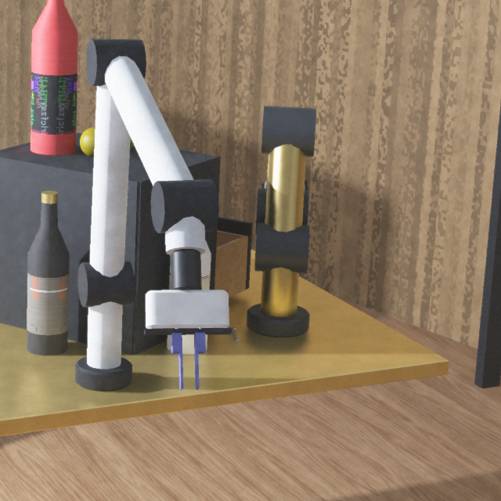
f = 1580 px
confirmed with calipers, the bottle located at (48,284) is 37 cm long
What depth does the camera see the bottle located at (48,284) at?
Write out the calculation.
Real size = 37.0 cm (from the question)
Edges: (46, 355), (49, 191)
Size in pixels = sqrt((49 - 46)^2 + (355 - 191)^2) = 164 px
Distance = focal length * real size / size in pixels = 1580 * 37.0 / 164 = 356.5 cm
